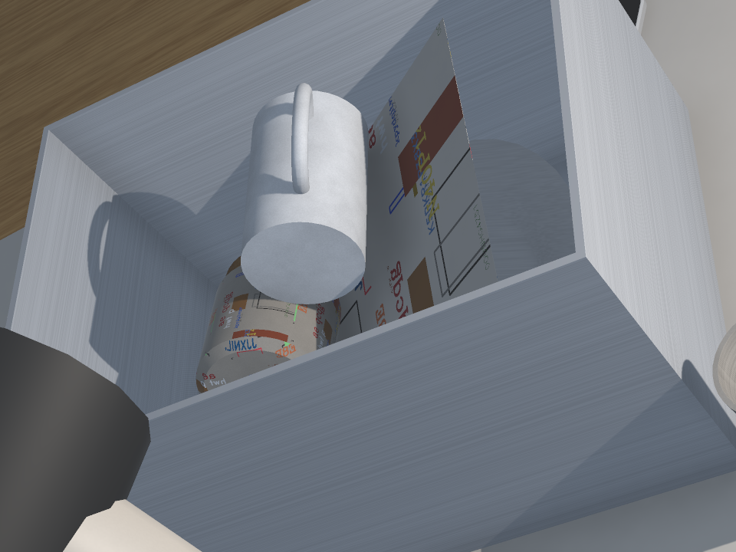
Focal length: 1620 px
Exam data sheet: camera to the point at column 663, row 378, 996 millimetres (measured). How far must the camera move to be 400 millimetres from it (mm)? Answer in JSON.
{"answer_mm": 596}
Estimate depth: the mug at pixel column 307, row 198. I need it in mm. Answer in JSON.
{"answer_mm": 1105}
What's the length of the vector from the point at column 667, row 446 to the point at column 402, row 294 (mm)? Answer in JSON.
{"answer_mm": 214}
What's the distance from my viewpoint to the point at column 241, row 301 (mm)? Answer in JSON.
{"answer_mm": 1157}
